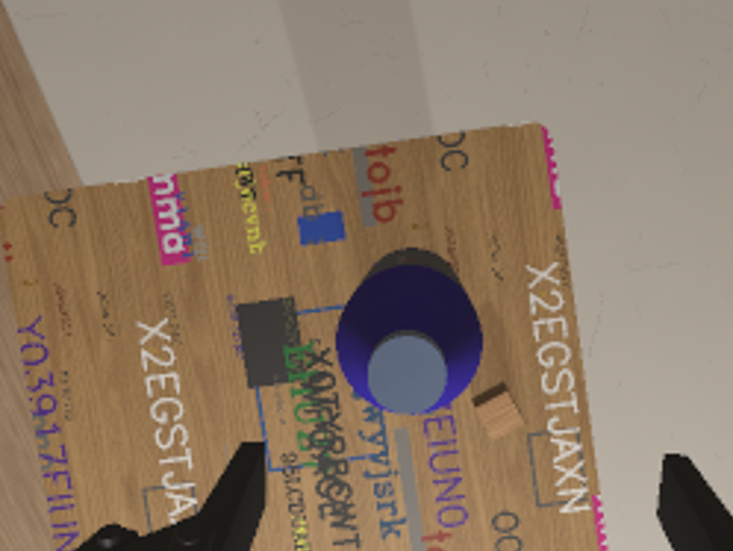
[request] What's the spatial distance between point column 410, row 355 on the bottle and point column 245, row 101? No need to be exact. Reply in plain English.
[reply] Point column 410, row 355 on the bottle and point column 245, row 101 are 11in apart.
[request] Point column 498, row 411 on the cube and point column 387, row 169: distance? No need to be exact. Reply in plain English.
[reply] From point column 498, row 411 on the cube to point column 387, row 169 it is 7in.
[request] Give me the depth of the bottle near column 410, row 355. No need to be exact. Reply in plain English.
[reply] The distance from the camera to the bottle near column 410, row 355 is 11in.
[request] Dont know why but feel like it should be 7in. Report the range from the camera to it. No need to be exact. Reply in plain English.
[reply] Measured from the camera, the bottle near column 410, row 355 is 11in away.
